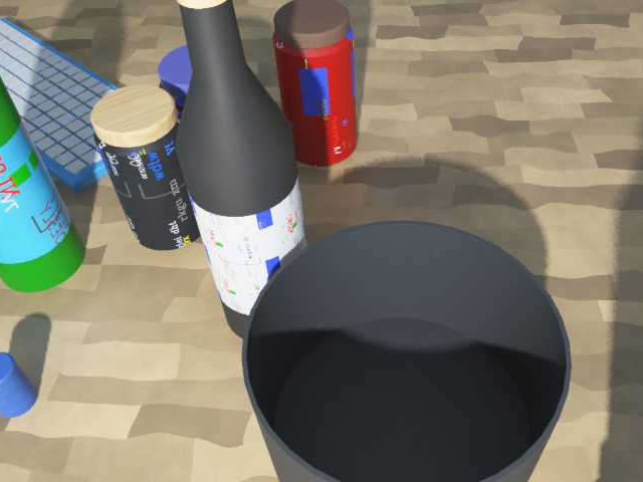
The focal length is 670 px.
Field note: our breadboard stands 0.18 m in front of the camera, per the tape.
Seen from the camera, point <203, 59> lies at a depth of 0.377 m.
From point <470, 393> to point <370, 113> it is 0.359 m.
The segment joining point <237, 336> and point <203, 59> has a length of 0.254 m.
